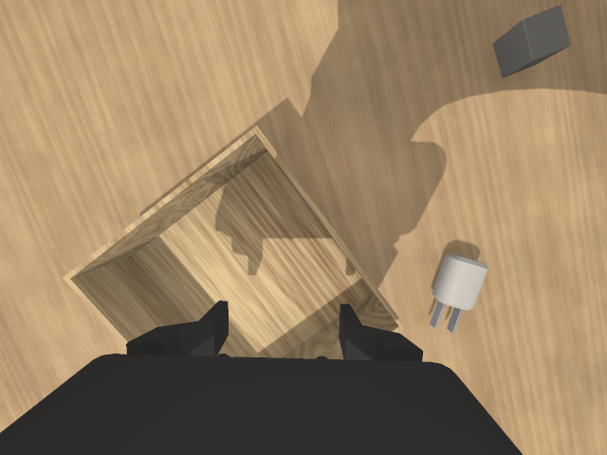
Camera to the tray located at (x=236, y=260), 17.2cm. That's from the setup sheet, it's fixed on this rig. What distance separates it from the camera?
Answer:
17.2cm
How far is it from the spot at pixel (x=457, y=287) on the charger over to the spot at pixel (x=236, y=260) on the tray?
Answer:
approx. 14.4cm
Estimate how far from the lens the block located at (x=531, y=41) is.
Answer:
approx. 14.1cm
